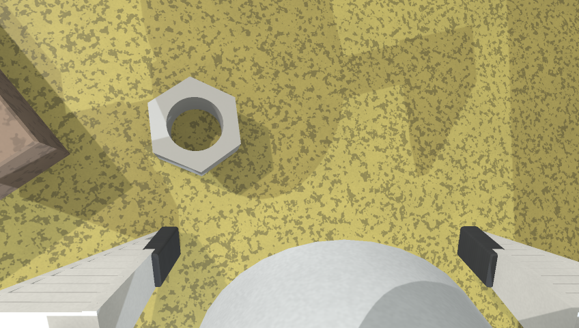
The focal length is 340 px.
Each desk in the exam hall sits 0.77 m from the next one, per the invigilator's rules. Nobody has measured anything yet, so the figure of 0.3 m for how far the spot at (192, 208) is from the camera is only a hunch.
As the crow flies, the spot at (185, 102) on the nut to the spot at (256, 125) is 0.032 m.
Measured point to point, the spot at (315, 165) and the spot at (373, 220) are 0.037 m apart.
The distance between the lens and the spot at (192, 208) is 0.141 m.
